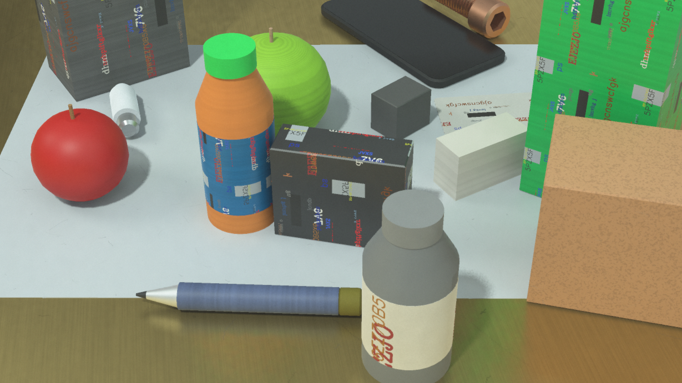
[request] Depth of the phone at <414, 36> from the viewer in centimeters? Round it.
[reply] Around 81 cm.
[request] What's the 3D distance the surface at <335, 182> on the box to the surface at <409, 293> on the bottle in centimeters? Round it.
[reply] Around 12 cm.
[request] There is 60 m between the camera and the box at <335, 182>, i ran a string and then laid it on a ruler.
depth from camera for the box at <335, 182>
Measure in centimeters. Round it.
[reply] Roughly 60 cm. The 60 m figure must have the wrong number or unit.
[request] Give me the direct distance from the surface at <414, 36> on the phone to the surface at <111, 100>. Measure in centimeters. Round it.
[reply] Around 25 cm.
